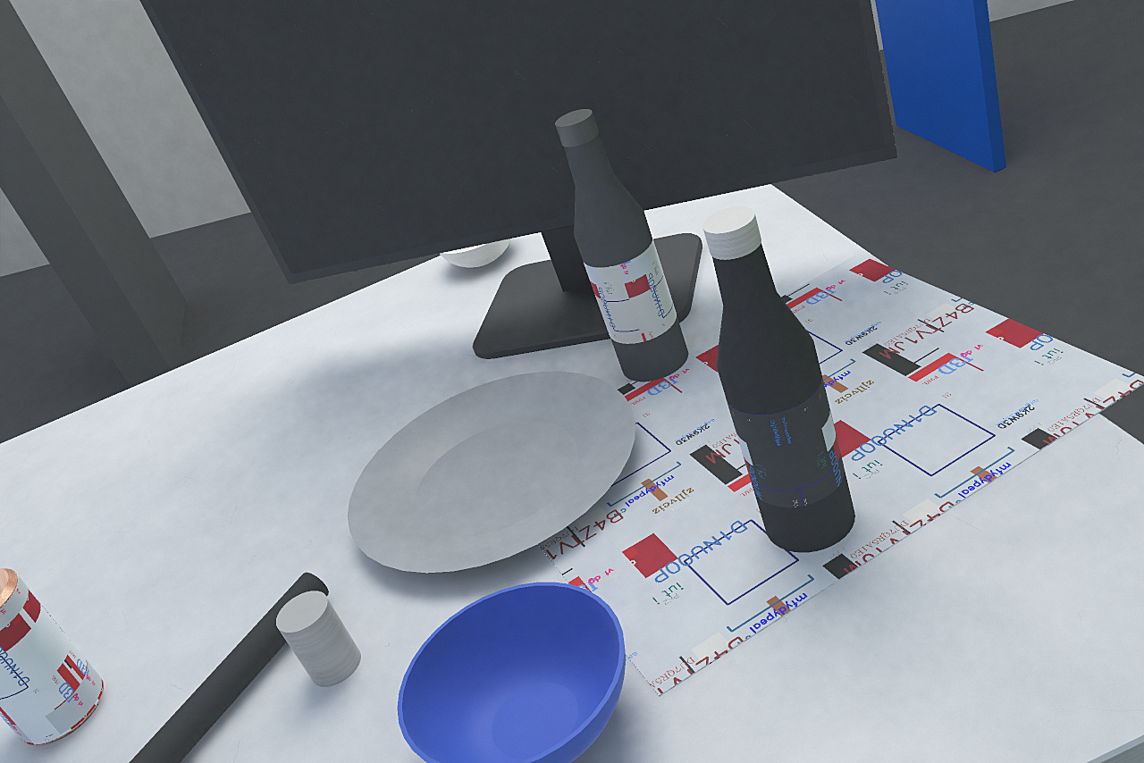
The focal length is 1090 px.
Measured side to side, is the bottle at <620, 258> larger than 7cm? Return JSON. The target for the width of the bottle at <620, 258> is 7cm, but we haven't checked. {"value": false}
